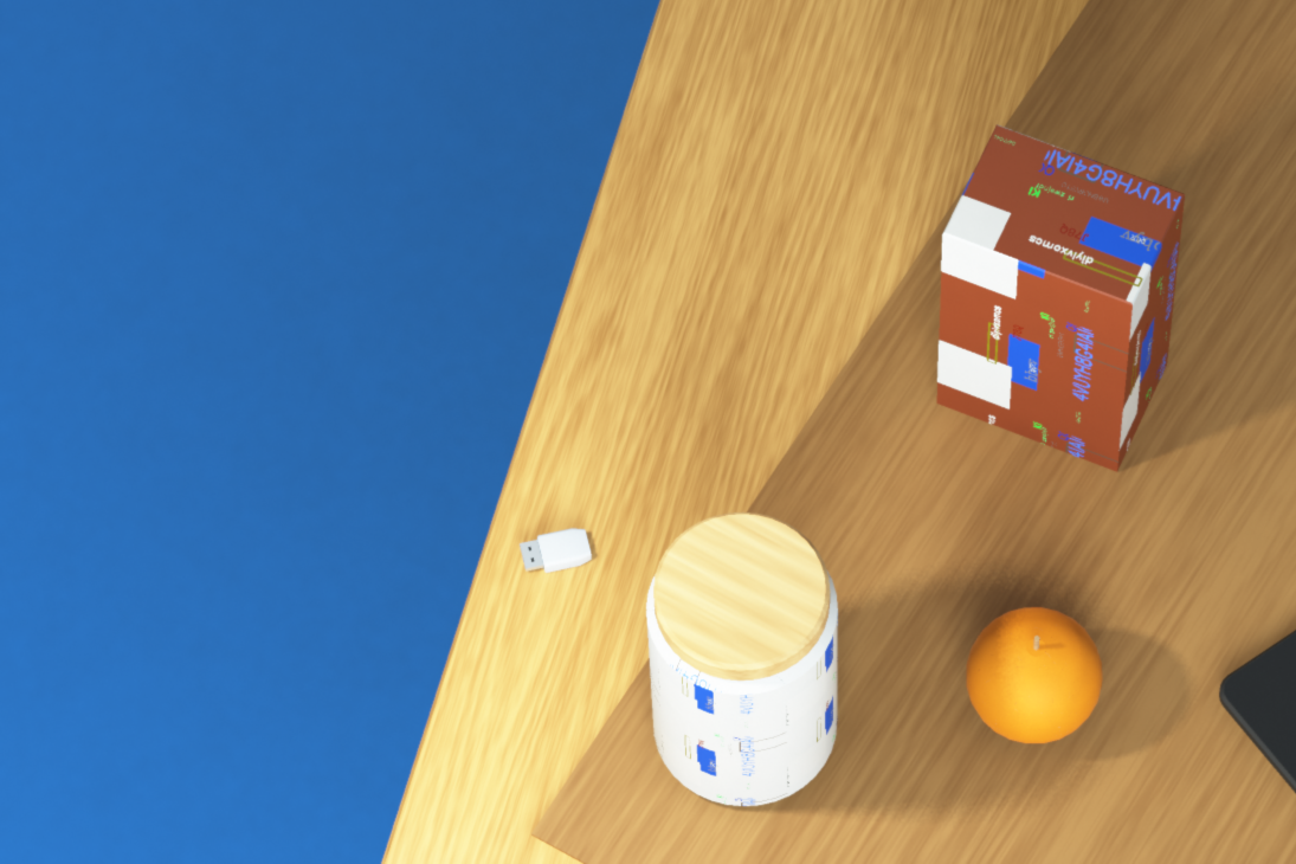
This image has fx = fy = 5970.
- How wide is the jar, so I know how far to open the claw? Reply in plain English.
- 0.09 meters
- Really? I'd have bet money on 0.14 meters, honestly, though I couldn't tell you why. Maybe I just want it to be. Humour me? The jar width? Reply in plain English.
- 0.09 meters wide.
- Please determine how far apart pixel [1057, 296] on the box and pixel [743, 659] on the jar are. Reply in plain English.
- ~0.24 meters
